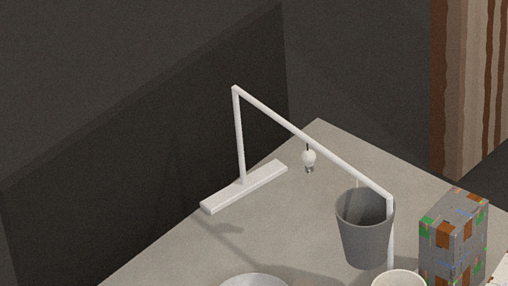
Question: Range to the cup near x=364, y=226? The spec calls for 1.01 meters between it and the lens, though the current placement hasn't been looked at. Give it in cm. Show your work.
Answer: Physical size ≈ 11.8 cm
Edge pixels: (354, 267), (368, 187)
Size in the image = √((368 - 354)² + (267 - 187)²) = 81 px
Focal length ≈ 1500 px
Depth = focal length × physical size / size in the image = 1500 × 11.8 / 81 = 218.5 cm
